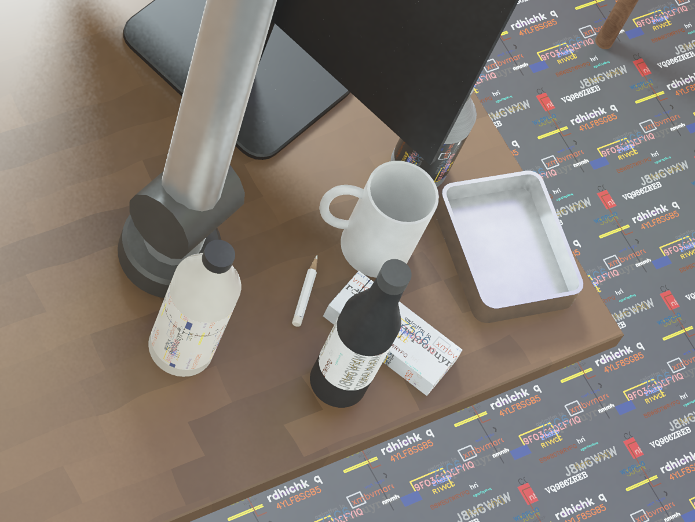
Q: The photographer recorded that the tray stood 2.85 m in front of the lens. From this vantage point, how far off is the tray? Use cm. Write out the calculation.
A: Distance = 285.0 cm, as given
No estimate is needed, so the answer is 285.0 cm.
